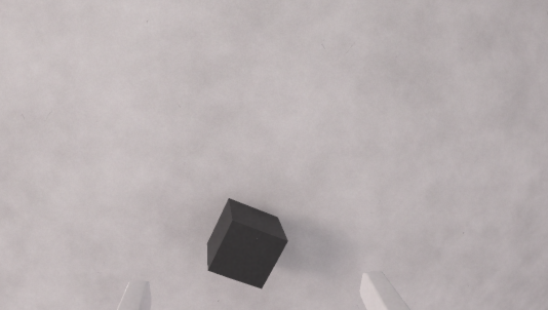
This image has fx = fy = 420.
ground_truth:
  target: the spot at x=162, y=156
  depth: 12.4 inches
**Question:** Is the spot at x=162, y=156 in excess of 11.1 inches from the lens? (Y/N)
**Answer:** Y

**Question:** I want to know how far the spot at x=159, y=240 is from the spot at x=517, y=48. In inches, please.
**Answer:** approximately 14.4 inches

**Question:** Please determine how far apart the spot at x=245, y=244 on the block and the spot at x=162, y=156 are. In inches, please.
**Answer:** approximately 3.7 inches

